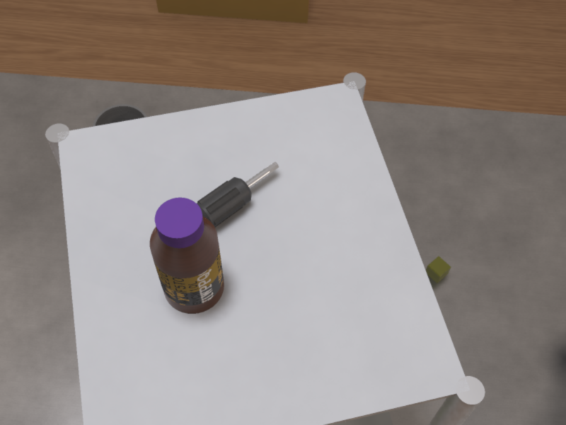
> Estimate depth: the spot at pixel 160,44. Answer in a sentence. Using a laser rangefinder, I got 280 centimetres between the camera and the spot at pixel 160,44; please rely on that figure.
The depth is 280 centimetres.
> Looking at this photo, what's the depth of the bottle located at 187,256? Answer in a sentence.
The camera is 58.6 centimetres from the bottle located at 187,256.
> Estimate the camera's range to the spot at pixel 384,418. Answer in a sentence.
The depth is 96.8 centimetres.
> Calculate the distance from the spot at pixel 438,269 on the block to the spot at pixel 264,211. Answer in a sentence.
It comes to 42.7 centimetres.
